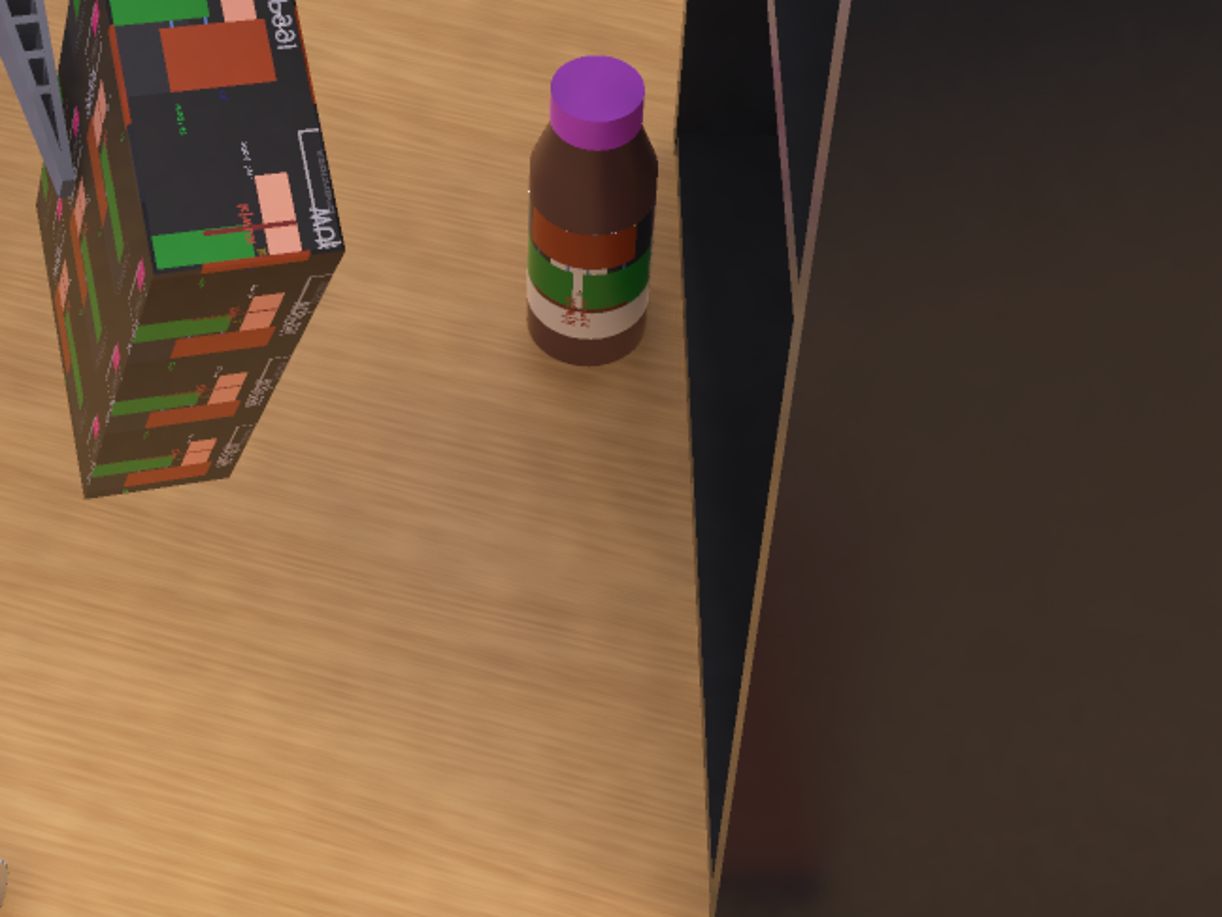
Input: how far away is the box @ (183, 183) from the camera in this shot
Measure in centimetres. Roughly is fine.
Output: 50 centimetres.
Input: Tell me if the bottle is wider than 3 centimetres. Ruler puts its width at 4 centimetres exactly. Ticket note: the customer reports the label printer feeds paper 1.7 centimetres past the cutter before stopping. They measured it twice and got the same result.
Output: Yes.
